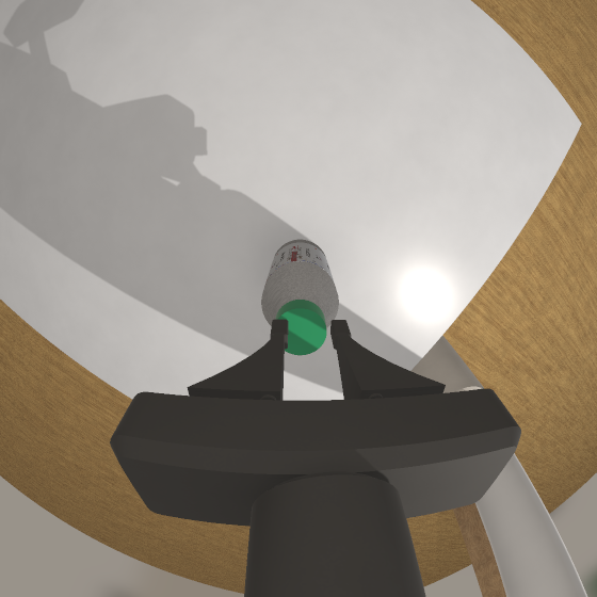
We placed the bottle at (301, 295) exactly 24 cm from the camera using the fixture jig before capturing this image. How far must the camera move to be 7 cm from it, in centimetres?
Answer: That comes to 17 cm.
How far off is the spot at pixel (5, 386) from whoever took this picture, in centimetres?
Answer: 192.5 cm.
